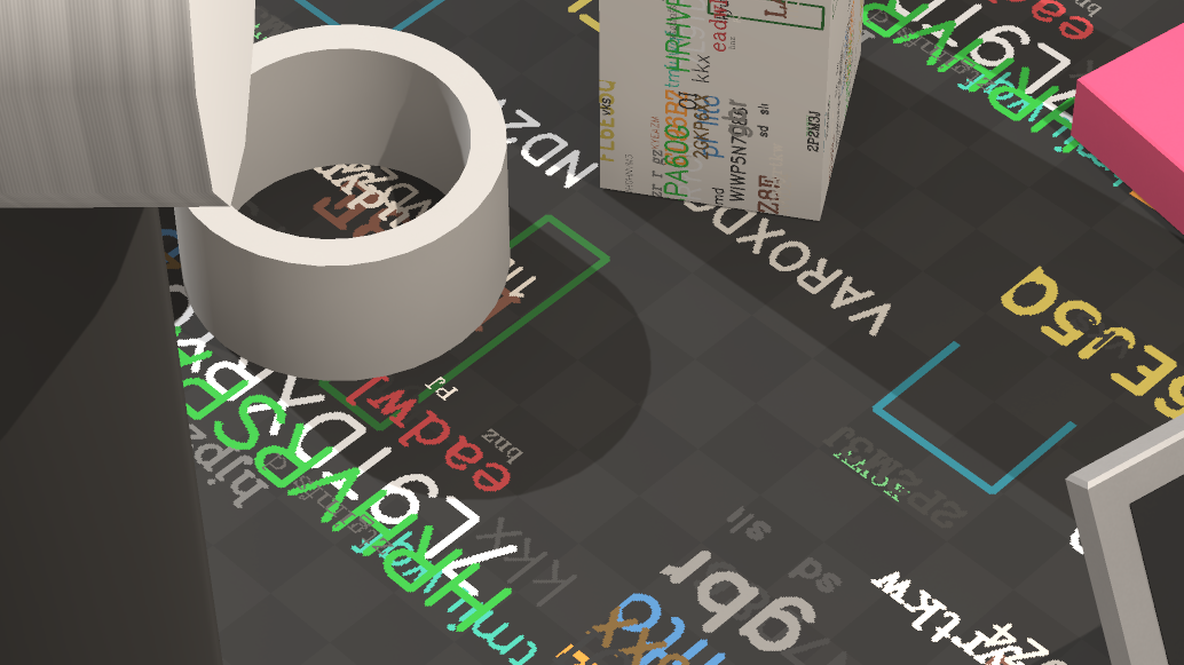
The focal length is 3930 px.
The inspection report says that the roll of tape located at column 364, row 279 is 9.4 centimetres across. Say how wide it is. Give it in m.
0.094

